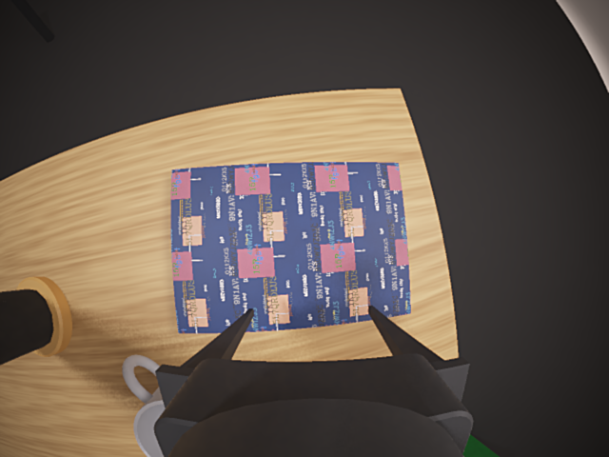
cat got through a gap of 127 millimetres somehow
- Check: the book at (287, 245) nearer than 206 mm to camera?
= nope
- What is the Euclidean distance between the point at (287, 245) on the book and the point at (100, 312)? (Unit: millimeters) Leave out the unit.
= 207
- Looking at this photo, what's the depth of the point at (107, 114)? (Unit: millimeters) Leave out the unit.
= 1057
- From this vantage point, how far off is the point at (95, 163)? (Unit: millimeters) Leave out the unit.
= 240
